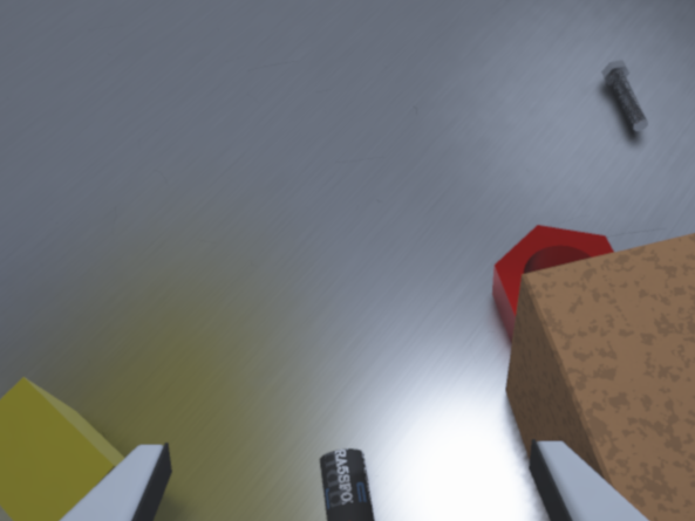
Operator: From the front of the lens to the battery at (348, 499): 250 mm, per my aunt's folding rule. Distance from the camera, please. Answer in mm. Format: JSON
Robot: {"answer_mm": 250}
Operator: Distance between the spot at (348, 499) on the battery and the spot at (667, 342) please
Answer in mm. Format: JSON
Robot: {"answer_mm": 135}
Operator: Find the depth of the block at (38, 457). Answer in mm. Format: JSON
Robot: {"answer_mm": 252}
